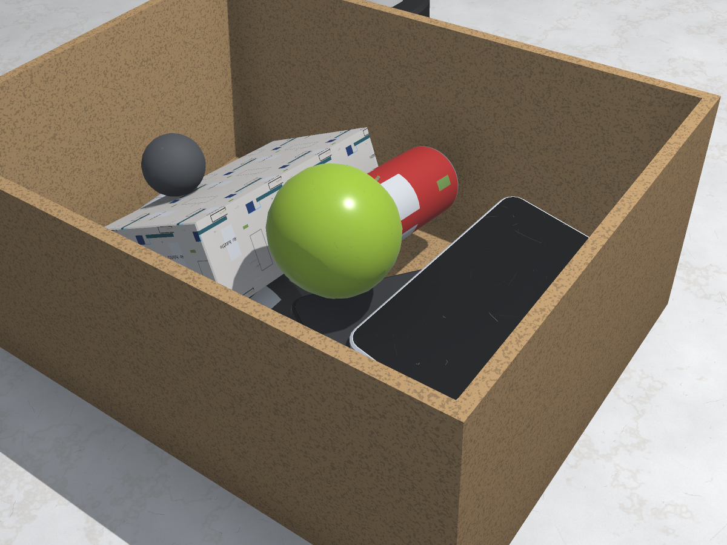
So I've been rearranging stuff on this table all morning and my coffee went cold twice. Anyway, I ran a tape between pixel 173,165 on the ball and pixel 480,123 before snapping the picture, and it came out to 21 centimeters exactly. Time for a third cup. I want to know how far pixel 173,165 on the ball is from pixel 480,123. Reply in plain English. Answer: The 3D distance between pixel 173,165 on the ball and pixel 480,123 comes to 21 centimeters.
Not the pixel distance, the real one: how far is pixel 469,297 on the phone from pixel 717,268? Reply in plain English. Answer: From pixel 469,297 on the phone to pixel 717,268 it is 24 centimeters.
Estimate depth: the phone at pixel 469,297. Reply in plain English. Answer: The range from the camera to the phone at pixel 469,297 is 51 centimeters.
